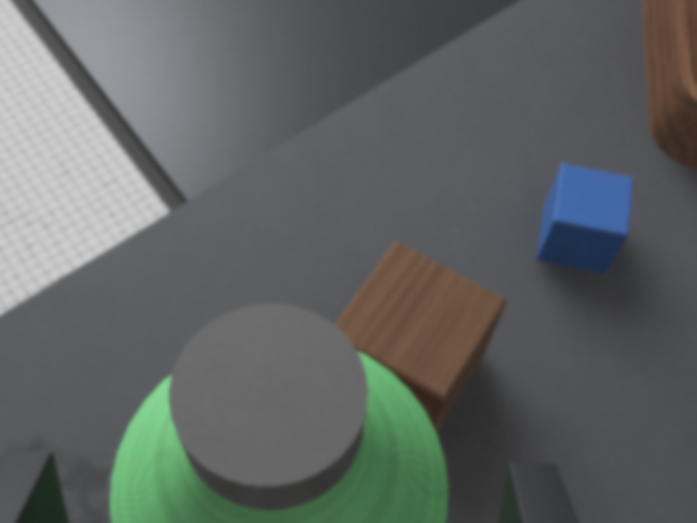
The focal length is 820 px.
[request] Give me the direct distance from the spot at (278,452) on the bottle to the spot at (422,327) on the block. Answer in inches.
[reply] 5.7 inches
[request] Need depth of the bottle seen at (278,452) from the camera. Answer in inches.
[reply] 4.6 inches
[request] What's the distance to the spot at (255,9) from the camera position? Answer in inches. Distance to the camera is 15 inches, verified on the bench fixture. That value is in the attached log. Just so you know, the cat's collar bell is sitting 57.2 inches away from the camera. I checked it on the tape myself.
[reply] 15 inches
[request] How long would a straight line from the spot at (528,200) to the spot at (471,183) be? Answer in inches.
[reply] 0.9 inches
